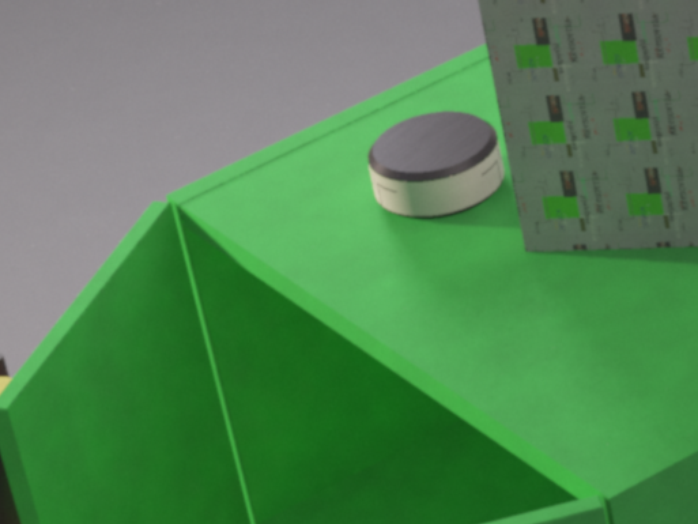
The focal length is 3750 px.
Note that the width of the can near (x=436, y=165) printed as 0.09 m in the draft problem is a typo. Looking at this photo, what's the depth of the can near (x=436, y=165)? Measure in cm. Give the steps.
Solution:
True span: about 8.3 cm
Edges: (372, 178), (499, 152)
Apparent span = sqrt((499 - 372)^2 + (178 - 152)^2) = 130 px
Distance = focal length * true span / apparent span = 3750 * 8.3 / 130 = 239.4 cm
